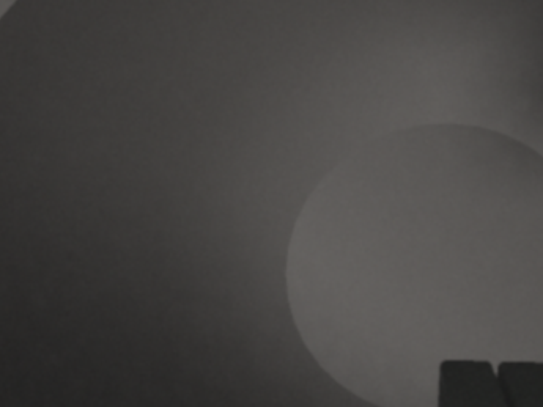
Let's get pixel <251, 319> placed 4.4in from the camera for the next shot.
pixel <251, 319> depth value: 7.5in
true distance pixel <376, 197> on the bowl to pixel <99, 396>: 3.1in
